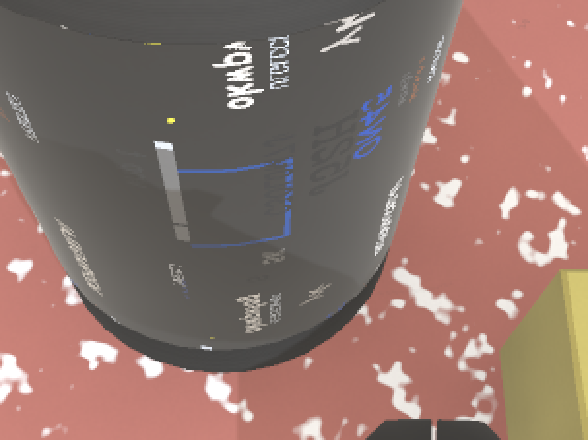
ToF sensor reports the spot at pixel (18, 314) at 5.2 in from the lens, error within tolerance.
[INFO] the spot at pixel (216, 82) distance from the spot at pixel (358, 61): 0.4 in
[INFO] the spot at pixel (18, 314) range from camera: 5.2 in
